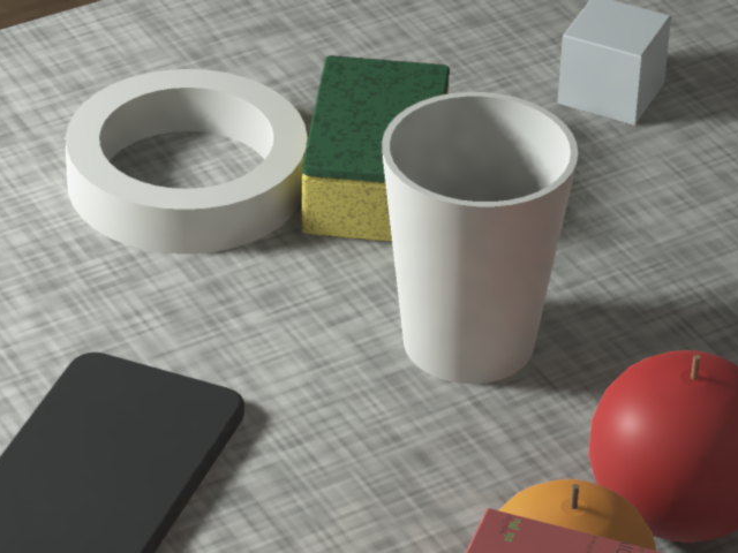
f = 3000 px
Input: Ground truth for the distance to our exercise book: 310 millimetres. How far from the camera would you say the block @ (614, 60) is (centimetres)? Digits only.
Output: 135.1
